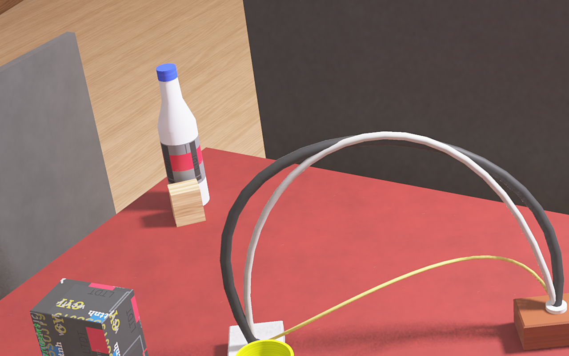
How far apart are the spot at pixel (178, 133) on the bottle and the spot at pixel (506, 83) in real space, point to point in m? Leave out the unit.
0.53
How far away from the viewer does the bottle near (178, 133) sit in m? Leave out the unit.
1.58
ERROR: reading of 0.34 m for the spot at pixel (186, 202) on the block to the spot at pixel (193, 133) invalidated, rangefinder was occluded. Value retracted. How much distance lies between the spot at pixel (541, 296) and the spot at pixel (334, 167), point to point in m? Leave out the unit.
0.72
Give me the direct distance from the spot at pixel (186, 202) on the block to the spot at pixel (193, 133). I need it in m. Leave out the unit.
0.11
